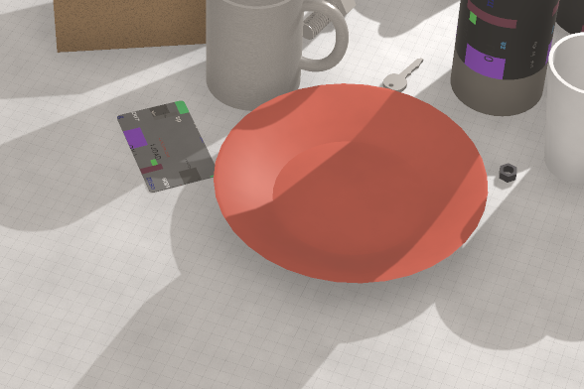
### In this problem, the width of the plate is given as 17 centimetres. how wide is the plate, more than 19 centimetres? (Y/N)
N

